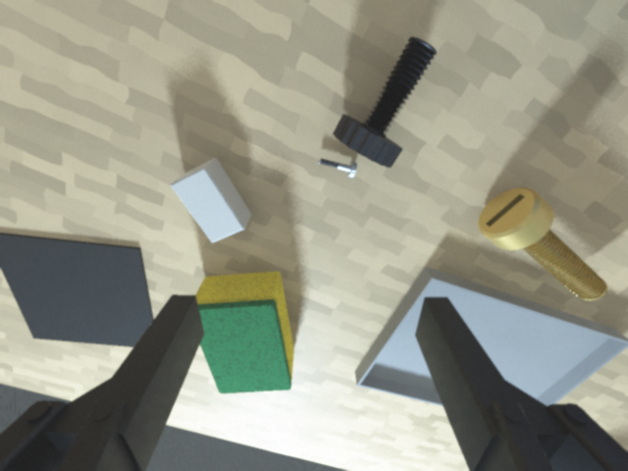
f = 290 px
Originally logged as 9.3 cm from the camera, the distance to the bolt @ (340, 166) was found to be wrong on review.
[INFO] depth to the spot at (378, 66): 16.4 cm
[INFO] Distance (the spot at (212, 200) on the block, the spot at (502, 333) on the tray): 26.5 cm
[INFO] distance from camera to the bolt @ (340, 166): 18.4 cm
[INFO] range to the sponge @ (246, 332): 20.9 cm
